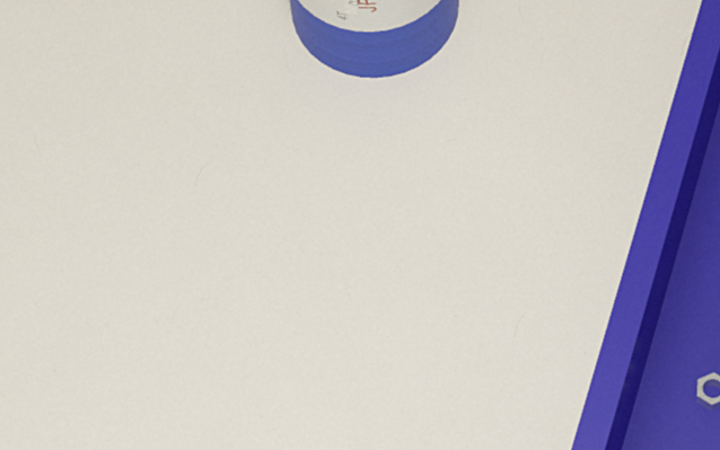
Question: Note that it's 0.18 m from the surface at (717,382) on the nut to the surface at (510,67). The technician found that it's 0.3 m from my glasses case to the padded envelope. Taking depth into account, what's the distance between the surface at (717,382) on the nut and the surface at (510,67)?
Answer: 0.18 m

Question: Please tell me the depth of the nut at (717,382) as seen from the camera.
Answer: approximately 1.3 m

